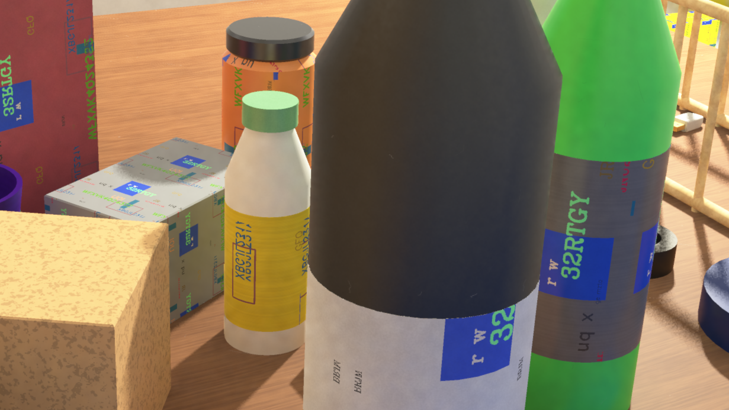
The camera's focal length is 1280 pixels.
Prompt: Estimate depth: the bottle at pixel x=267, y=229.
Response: Around 687 mm.

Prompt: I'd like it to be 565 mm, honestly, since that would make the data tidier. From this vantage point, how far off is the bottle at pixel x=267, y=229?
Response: Around 687 mm.

